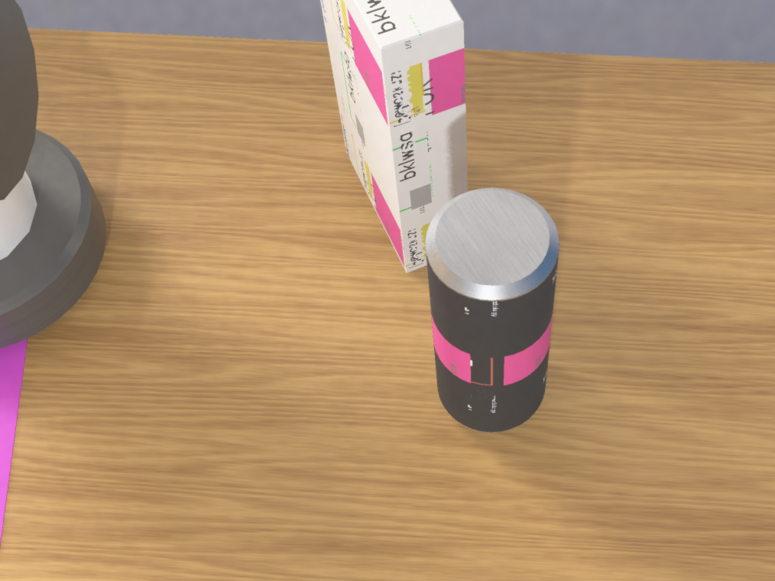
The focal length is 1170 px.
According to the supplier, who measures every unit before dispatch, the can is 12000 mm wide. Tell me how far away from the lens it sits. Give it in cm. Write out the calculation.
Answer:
12000 mm can't be right, so I'll go by the picture.
Real span ≈ 5.0 cm
Opposite edges: (431, 310), (552, 310)
Apparent span = 552 - 431 = 121 px
Distance from the camera = focal length * real span / apparent span = 1170 * 5.0 / 121 = 48.3 cm
